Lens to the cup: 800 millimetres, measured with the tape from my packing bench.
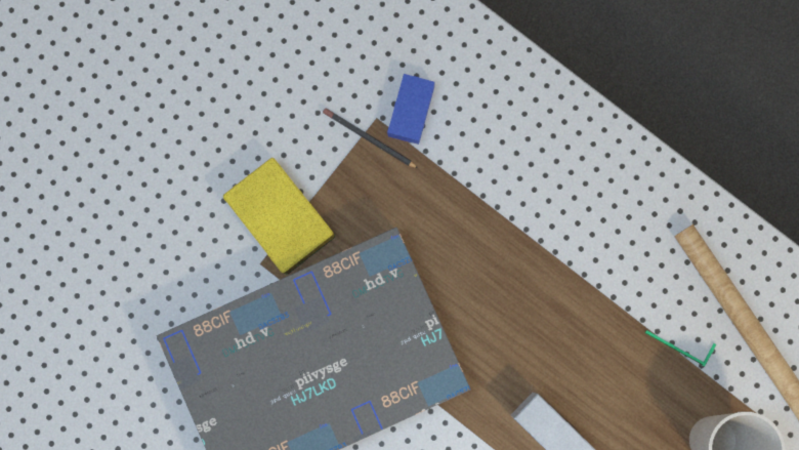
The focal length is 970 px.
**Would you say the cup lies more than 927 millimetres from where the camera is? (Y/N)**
N

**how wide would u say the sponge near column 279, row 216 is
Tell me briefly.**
For the sponge near column 279, row 216, the width is 54 millimetres.

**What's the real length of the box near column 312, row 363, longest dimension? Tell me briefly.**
The overall length of the box near column 312, row 363 works out to 212 millimetres.

